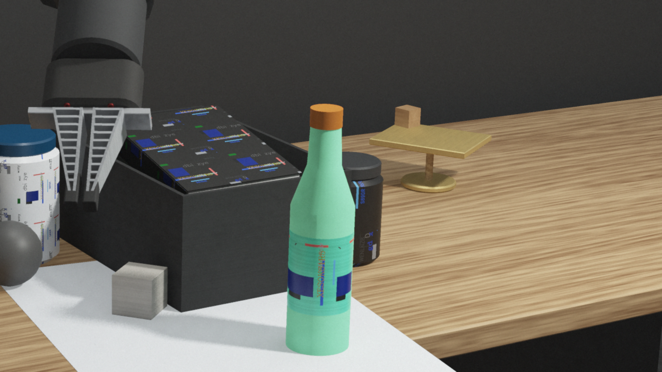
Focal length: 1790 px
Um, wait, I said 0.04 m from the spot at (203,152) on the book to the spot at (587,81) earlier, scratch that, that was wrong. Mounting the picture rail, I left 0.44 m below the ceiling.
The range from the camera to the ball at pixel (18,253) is 1.78 m.
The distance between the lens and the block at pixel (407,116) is 2.23 m.
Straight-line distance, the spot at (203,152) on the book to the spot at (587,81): 1.03 m.
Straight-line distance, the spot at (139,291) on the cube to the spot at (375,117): 0.86 m.
